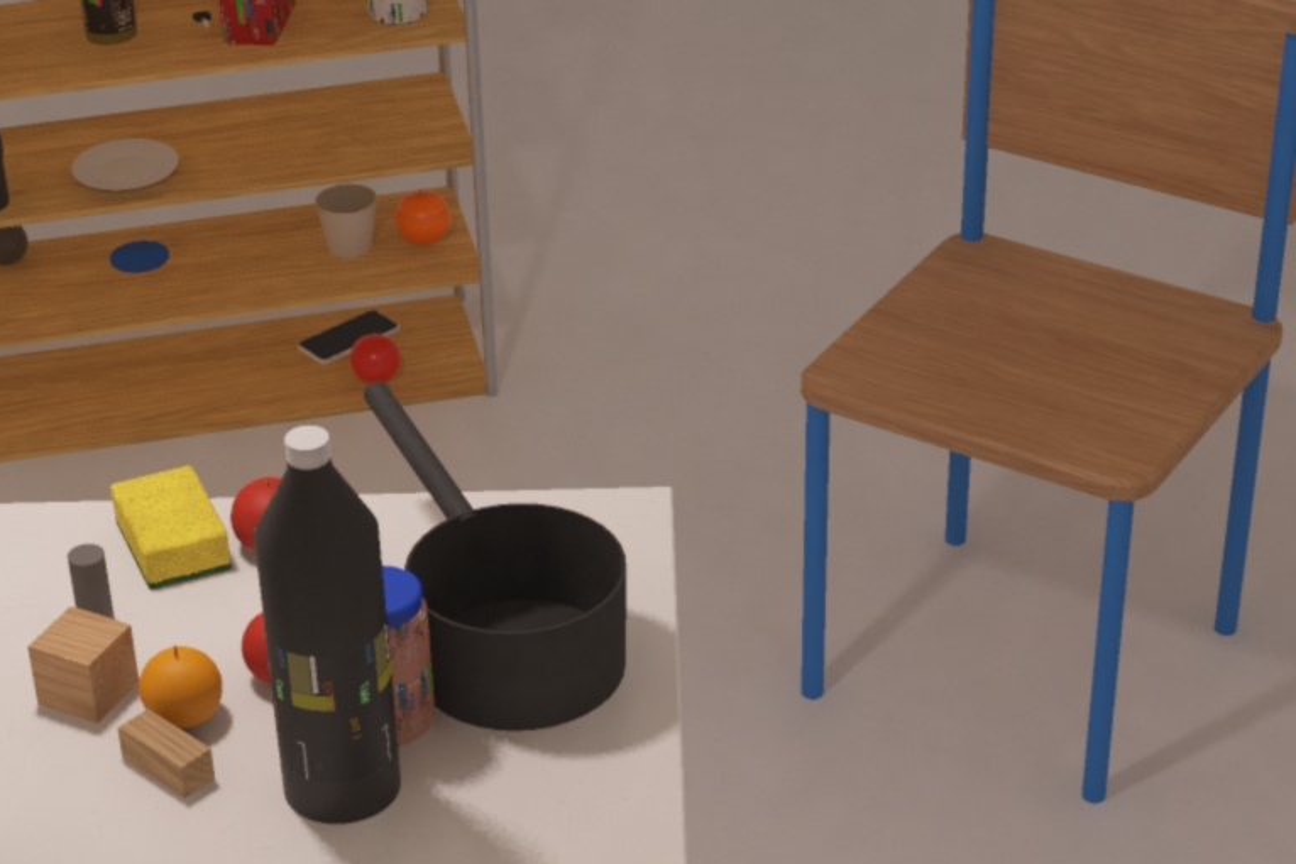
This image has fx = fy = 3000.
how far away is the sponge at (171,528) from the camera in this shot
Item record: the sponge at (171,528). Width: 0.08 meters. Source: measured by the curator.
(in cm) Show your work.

Real size ≈ 8.0 cm (given)
Opposite edges: (123, 539), (217, 515)
Size in the image = sqrt((217 - 123)^2 + (539 - 515)^2) = 97 px
Depth = focal length * real size / size in the image = 3000 * 8.0 / 97 = 247.4 cm
